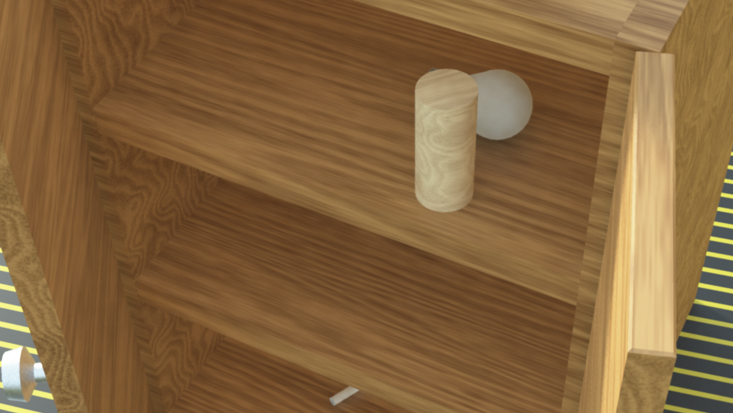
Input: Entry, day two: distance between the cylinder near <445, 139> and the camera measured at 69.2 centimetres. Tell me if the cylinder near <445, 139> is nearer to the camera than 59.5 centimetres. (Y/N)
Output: N
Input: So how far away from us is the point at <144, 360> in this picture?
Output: 99.7 centimetres
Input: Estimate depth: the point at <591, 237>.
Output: 66.6 centimetres
